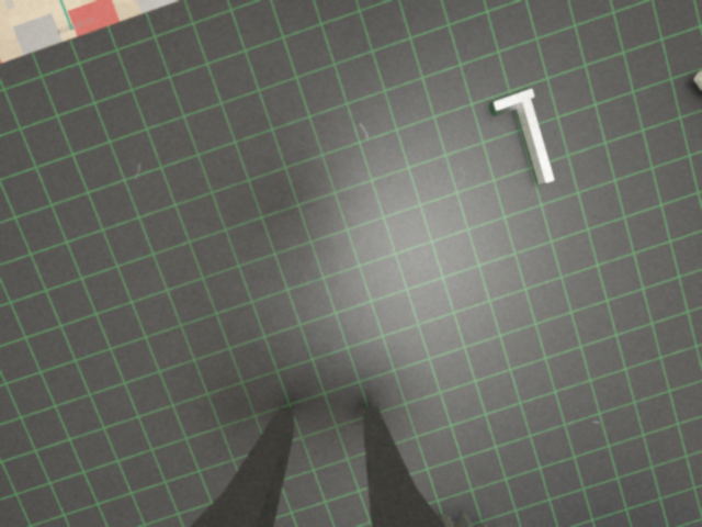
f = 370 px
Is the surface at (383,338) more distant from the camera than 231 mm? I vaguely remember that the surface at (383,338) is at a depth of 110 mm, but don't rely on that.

No

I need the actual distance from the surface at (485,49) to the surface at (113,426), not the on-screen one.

214 mm

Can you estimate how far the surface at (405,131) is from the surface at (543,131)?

55 mm

